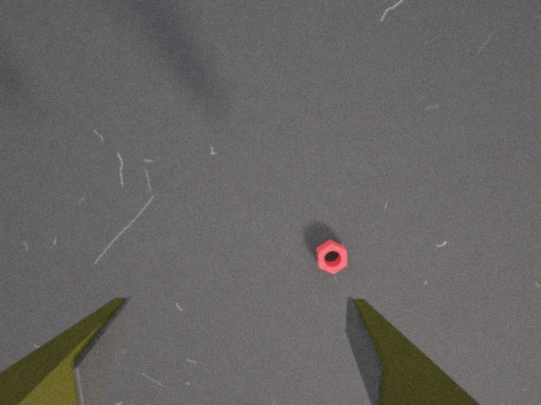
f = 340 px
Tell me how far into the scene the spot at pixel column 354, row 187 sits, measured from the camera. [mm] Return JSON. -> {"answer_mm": 158}
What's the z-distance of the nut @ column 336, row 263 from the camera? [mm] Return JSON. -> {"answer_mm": 163}
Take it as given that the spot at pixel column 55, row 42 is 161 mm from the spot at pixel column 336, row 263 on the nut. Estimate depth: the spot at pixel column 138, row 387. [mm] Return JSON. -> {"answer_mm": 185}
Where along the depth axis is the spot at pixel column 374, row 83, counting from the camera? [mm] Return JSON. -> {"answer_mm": 148}
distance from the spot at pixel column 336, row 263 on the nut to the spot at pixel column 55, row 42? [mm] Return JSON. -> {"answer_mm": 161}
